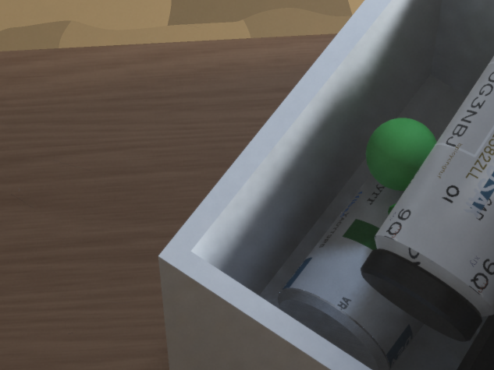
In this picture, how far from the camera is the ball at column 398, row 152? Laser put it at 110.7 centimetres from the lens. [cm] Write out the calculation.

Depth ≈ 110.7 cm (as stated)
So the depth is 110.7 cm.
